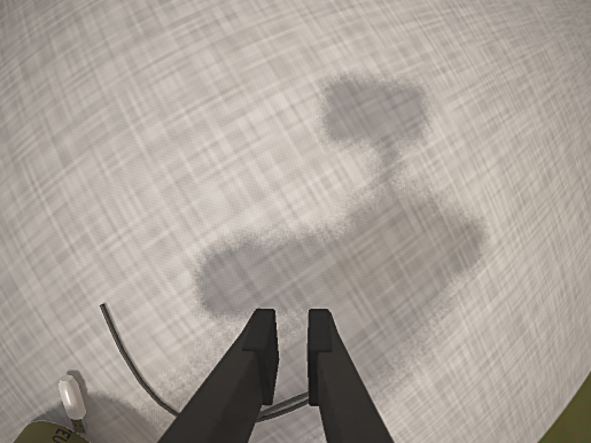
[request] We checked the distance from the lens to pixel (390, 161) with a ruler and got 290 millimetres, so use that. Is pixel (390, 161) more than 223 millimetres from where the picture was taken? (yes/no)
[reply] Yes
